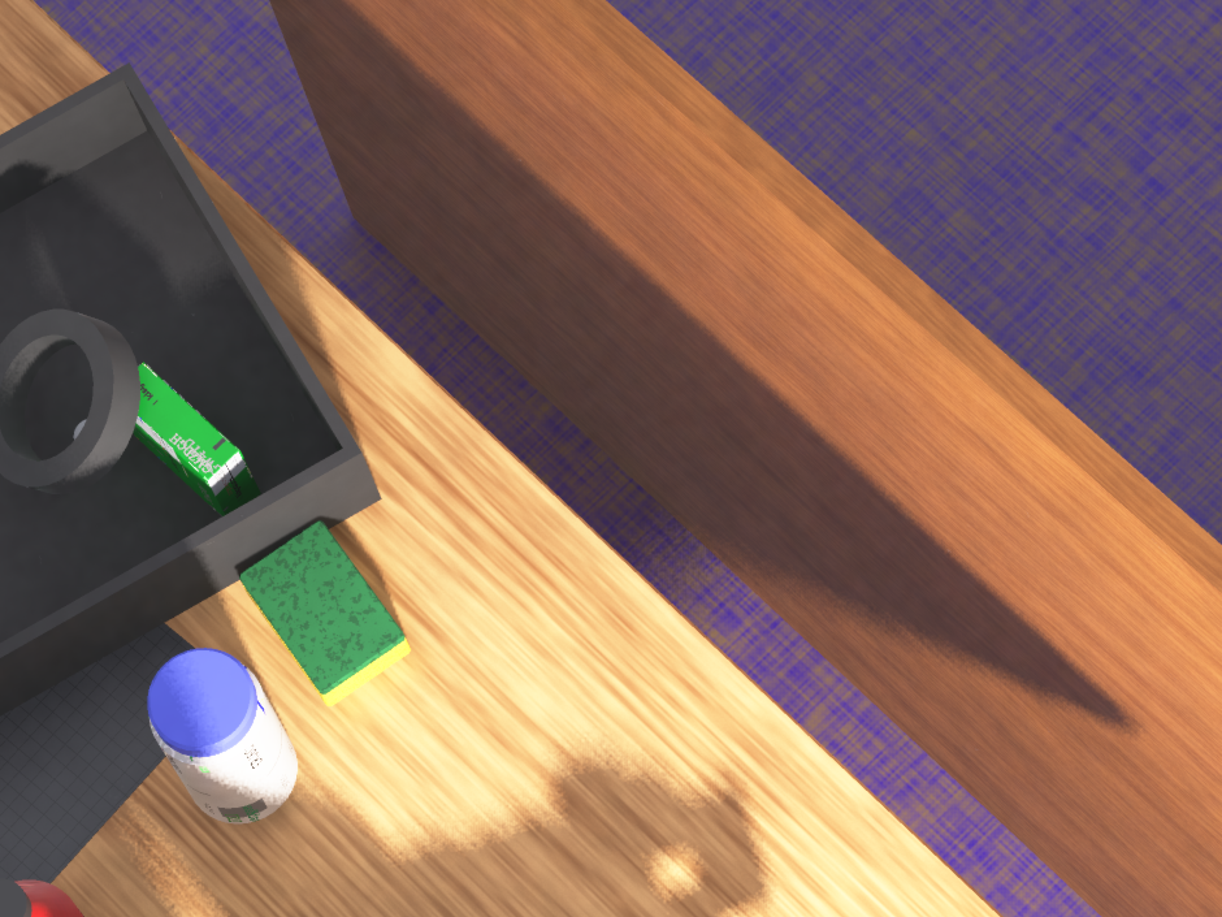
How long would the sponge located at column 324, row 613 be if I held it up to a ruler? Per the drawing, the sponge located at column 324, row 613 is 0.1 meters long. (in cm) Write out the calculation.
Actual size ≈ 10.0 cm (your figure)
No estimate is needed, so the answer is 10.0 cm.
